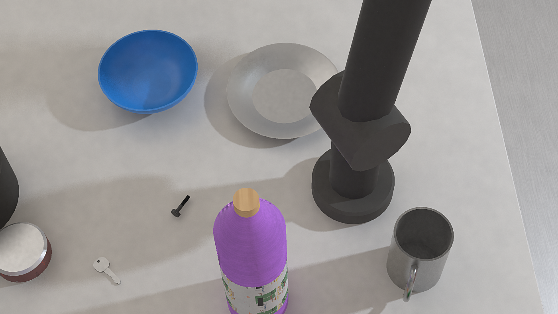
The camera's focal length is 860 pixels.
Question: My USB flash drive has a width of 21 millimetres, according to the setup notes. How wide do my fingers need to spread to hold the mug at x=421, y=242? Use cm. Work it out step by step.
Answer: Depth ≈ 116.8 cm
Edge pixels: (390, 245), (444, 264)
Span in the image = √((444 - 390)² + (264 - 245)²) = 57 px
Physical span = depth · span in the image / focal length = 116.8 · 57 / 860 = 7.7 cm
